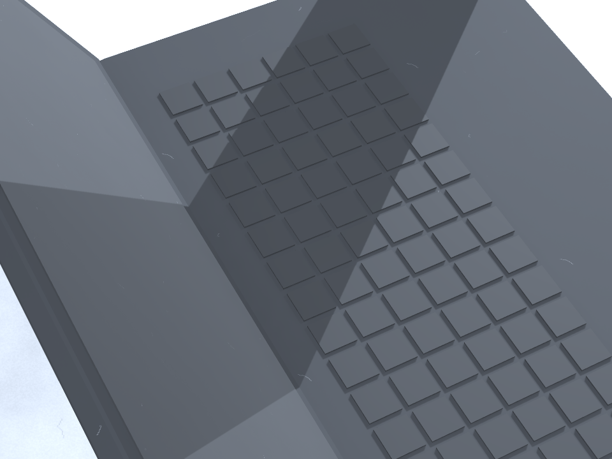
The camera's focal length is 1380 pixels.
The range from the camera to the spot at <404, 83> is 69.2 centimeters.
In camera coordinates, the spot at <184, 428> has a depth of 42 centimeters.
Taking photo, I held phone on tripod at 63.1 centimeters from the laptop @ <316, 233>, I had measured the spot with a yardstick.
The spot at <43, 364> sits 59.6 centimeters from the camera.
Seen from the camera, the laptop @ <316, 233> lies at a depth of 63.1 centimeters.
